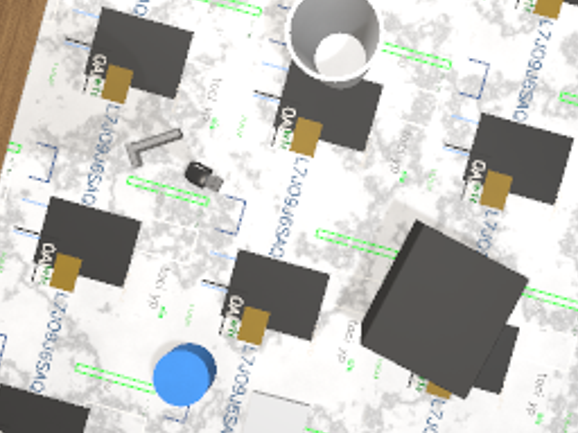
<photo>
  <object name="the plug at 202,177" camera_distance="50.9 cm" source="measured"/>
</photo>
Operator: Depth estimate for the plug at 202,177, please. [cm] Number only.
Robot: 50.9
